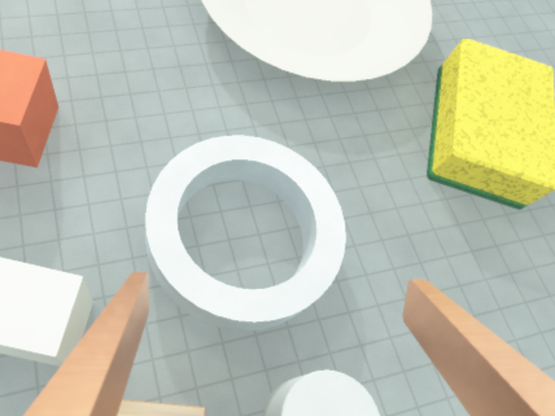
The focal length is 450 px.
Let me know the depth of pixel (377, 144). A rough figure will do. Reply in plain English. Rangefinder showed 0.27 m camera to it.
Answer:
Pixel (377, 144) sits 0.27 m from the camera.
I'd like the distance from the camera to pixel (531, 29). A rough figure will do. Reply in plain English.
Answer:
The camera depth at pixel (531, 29) is 0.35 m.
